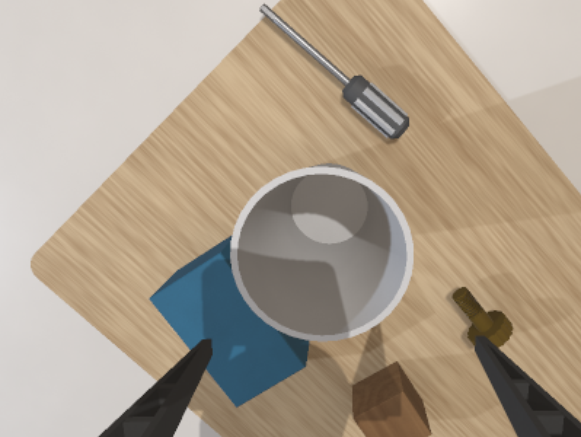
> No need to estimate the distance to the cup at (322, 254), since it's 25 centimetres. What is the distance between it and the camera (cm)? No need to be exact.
25
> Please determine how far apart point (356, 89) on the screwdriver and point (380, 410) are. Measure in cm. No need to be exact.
17
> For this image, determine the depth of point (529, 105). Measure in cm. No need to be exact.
24
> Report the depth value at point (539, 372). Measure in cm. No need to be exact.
27
